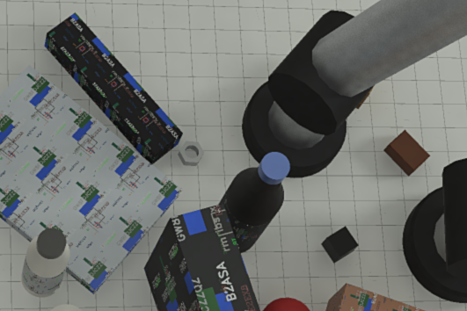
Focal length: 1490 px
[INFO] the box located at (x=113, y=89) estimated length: 0.2 m
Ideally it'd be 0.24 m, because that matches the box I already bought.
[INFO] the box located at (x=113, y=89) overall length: 0.2 m
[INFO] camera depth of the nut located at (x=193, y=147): 1.76 m
